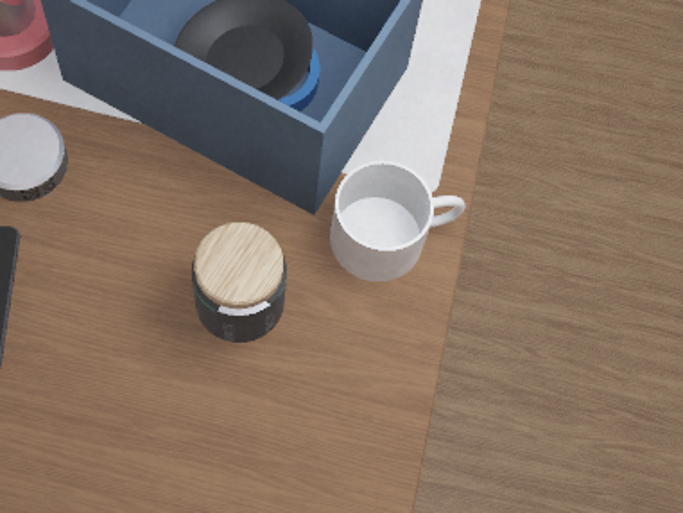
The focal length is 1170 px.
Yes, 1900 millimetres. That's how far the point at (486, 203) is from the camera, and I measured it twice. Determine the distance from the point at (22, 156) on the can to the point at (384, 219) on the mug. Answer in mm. approximately 367 millimetres
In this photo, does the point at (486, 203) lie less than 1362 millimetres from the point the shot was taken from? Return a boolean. false
